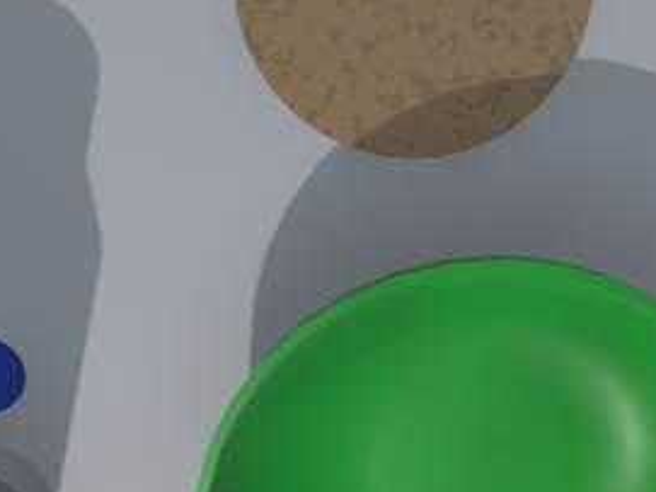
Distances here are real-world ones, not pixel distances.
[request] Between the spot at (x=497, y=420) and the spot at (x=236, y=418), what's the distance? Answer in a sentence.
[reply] Measured in 3D, the distance from the spot at (x=497, y=420) to the spot at (x=236, y=418) is 3.1 in.
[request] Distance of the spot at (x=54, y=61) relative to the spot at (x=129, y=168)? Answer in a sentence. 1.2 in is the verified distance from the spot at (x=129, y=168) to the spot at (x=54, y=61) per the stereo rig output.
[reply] Going straight from the spot at (x=129, y=168) to the spot at (x=54, y=61) covers 1.2 in.
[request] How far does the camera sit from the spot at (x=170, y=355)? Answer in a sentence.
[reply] The spot at (x=170, y=355) sits 11.7 in from the camera.
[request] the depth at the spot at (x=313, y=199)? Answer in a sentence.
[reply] Along the camera's viewing axis, the spot at (x=313, y=199) is 11.1 in out.
